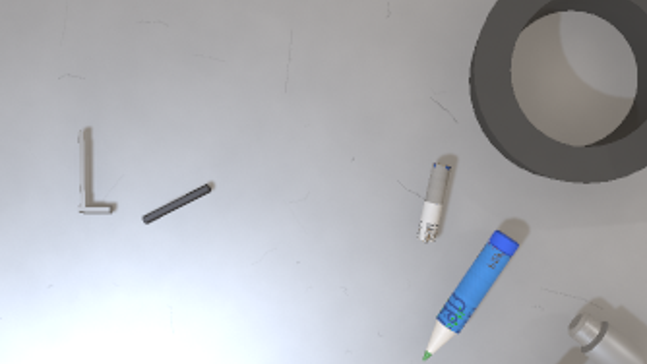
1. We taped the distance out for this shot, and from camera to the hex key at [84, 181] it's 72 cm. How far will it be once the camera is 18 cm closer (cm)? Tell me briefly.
That comes to 54 cm.
